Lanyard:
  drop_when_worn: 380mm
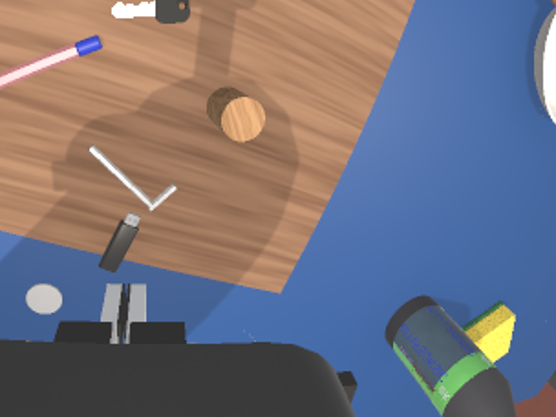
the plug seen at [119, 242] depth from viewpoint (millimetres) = 250
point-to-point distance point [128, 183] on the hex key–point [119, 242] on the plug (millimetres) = 37
